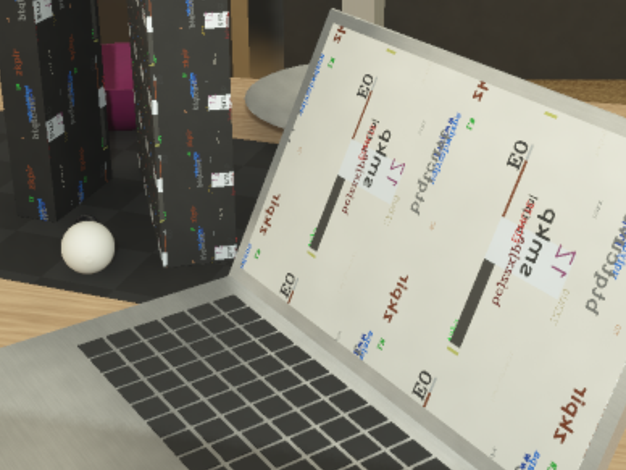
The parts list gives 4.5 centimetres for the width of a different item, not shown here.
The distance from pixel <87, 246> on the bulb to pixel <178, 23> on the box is 16.8 centimetres.
